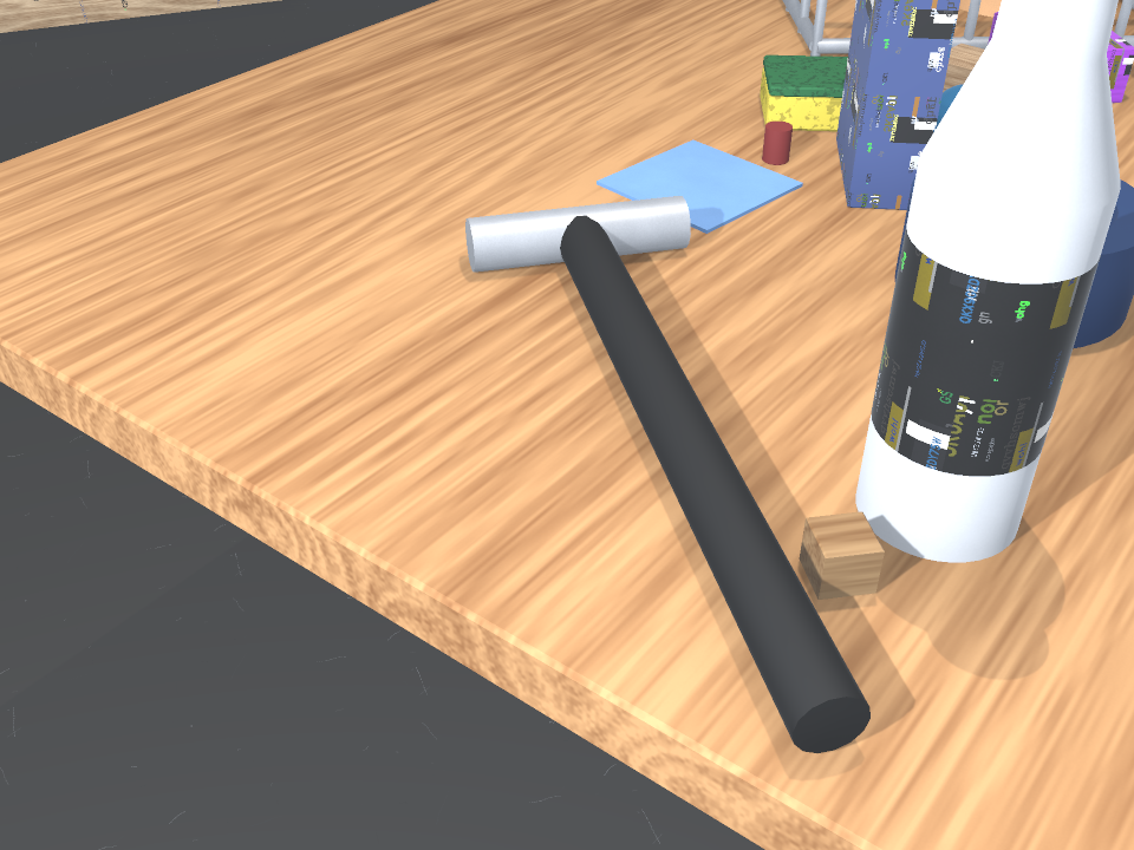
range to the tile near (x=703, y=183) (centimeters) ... 67.6
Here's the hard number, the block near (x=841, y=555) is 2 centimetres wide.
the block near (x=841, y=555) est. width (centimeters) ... 2
